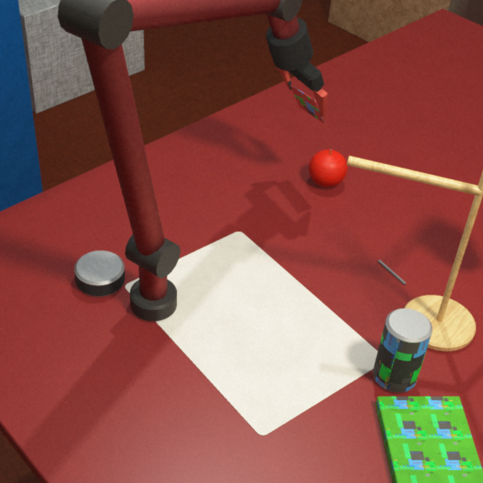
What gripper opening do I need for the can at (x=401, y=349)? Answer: 64 millimeters
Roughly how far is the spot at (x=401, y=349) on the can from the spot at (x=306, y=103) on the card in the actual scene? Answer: 532 millimeters
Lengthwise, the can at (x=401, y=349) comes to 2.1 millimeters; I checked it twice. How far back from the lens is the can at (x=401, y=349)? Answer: 1192 millimeters
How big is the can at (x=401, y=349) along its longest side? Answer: It looks closer to 130 millimeters, so I'd double-check that 2.1 millimeters.
